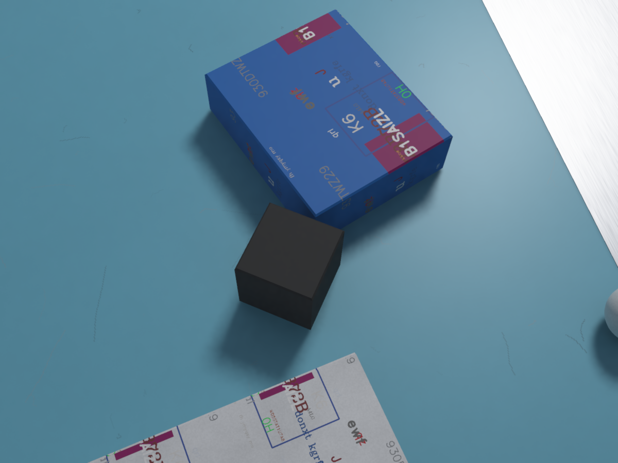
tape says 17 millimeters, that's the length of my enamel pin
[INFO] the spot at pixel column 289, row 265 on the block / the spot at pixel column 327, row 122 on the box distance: 77 millimeters.
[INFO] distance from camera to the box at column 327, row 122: 345 millimeters.
